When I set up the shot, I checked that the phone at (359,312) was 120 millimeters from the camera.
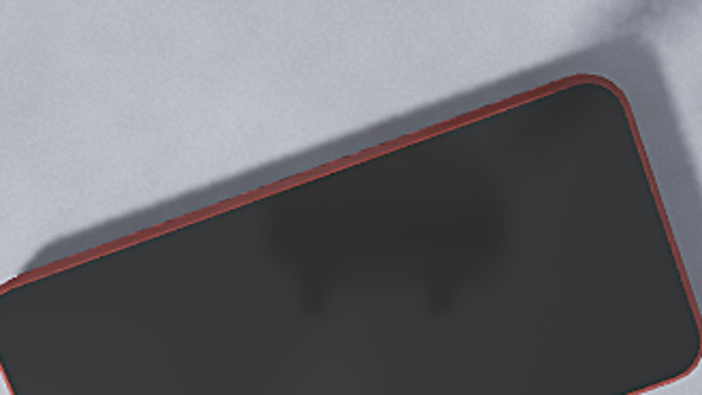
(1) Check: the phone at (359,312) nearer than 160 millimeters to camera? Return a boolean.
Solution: True
